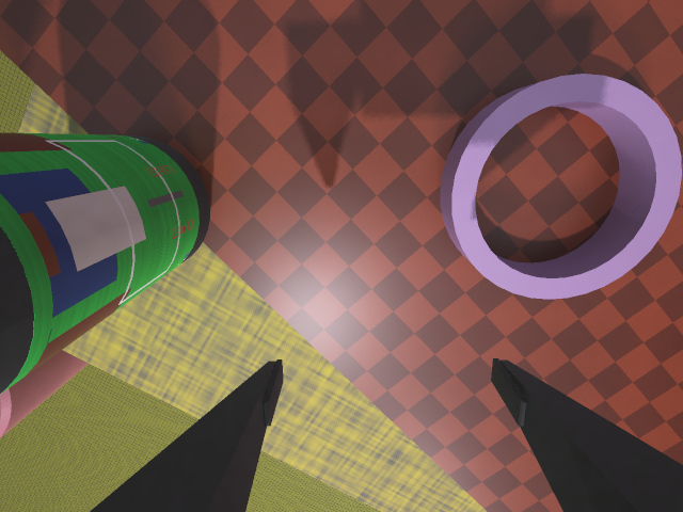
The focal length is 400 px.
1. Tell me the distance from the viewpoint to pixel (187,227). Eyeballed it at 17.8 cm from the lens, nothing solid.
Approximately 17.4 cm.
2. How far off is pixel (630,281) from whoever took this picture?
Approximately 20.5 cm.
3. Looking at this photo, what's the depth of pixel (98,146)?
Approximately 14 cm.
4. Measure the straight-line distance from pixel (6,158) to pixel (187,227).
Approximately 7.7 cm.
